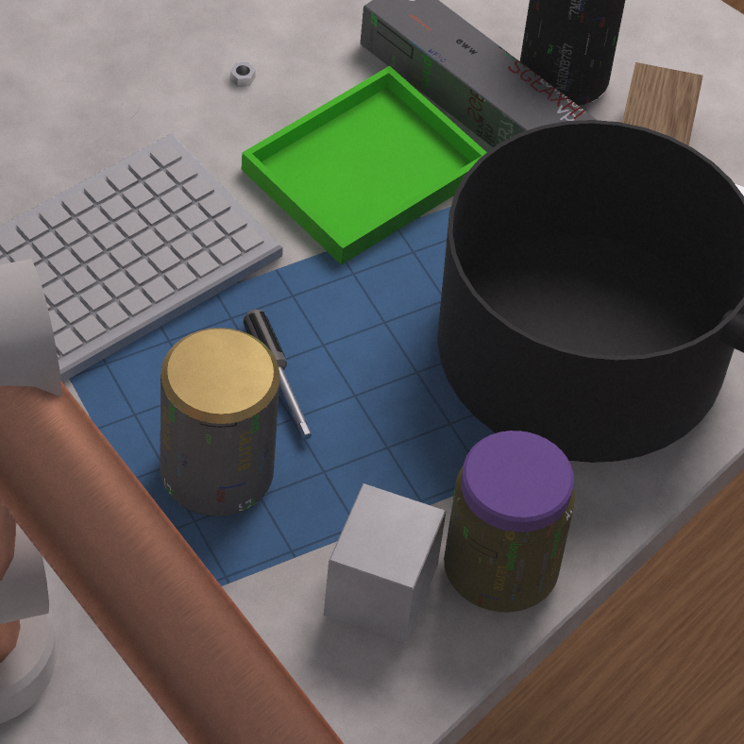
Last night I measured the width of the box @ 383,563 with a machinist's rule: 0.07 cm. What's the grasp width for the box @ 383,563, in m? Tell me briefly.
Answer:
Roughly 0.07 m. The 0.07 cm figure must have the wrong number or unit.
